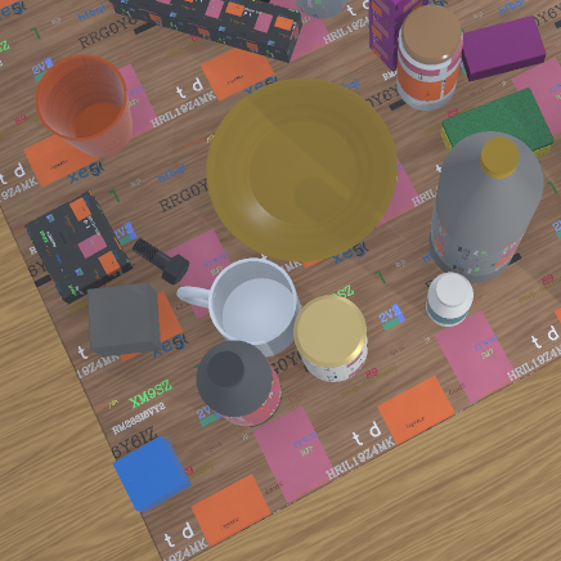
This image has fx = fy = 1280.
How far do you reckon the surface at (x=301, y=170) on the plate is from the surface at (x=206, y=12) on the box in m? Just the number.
0.19
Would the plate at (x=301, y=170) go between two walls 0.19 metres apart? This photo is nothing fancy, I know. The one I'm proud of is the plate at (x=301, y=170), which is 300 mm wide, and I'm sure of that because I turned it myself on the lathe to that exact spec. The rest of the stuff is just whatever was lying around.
no
